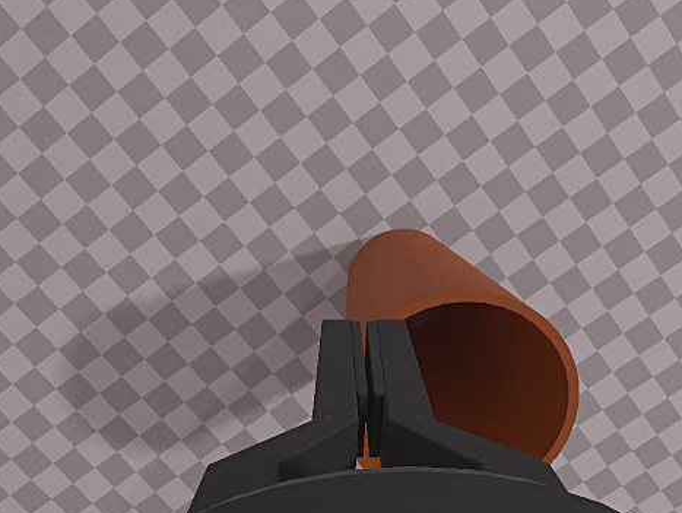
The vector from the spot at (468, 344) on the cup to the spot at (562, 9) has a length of 138 mm.
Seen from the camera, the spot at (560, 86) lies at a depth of 284 mm.
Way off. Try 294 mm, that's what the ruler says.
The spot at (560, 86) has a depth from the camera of 294 mm.
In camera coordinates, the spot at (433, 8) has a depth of 281 mm.
